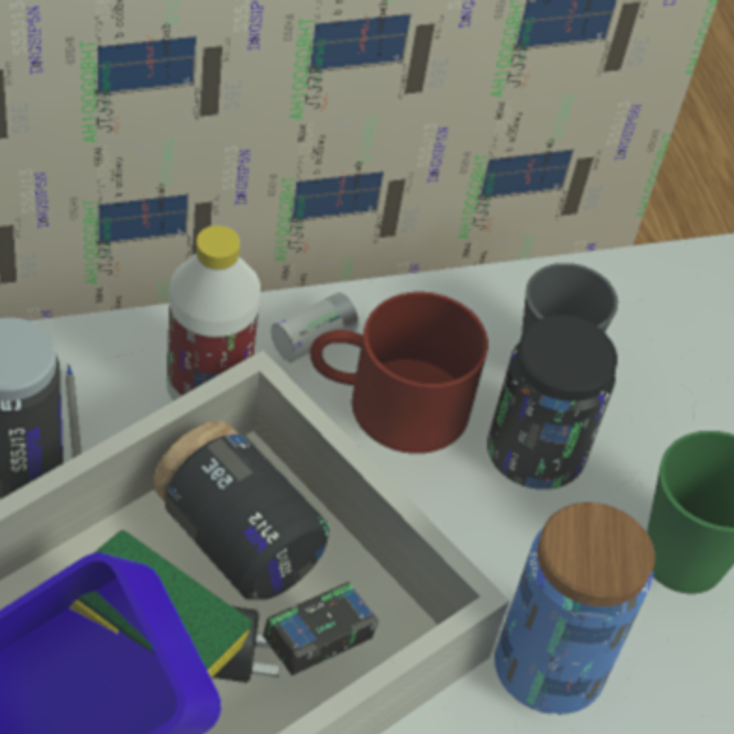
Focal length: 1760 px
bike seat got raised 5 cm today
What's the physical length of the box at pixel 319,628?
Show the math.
Depth ≈ 116.1 cm
Opposite edges: (273, 649), (365, 607)
Size in pixels = √((365 - 273)² + (649 - 607)²) = 101 px
Actual size = depth · size in pixels / focal length = 116.1 · 101 / 1760 = 6.7 cm
